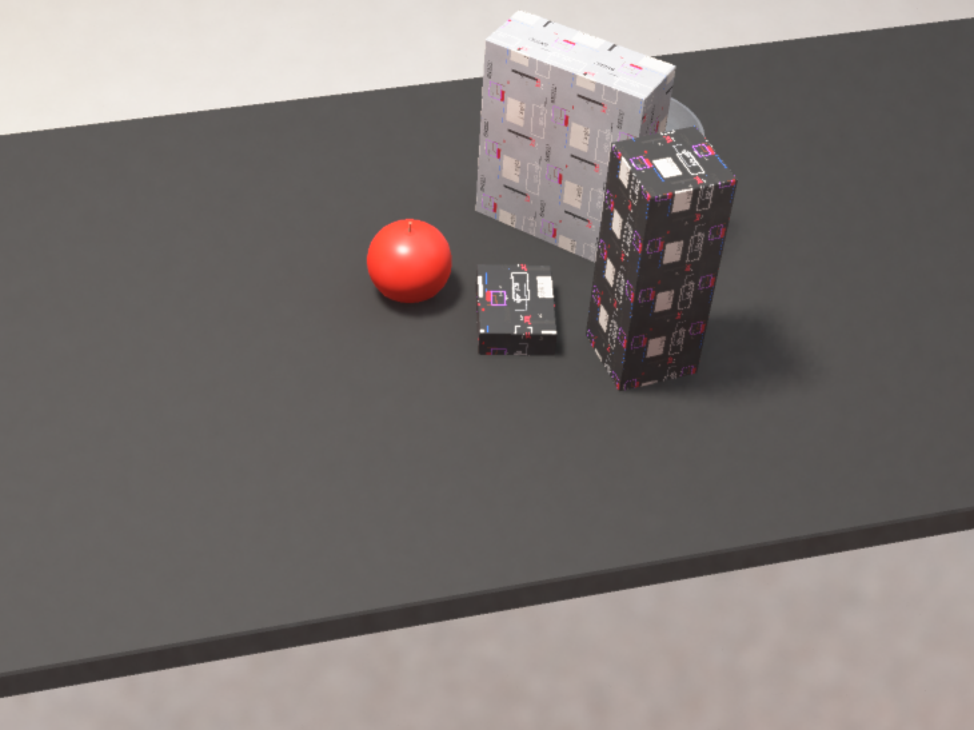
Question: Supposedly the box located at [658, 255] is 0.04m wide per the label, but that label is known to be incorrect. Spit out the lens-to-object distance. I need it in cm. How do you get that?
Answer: Real span ≈ 9.6 cm
Edge pixels: (596, 250), (718, 266)
Span in the image = √((718 - 596)² + (266 - 250)²) = 123 px
Focal length ≈ 1480 px
Depth = focal length · real span / span in the image = 1480 · 9.6 / 123 = 115.5 cm
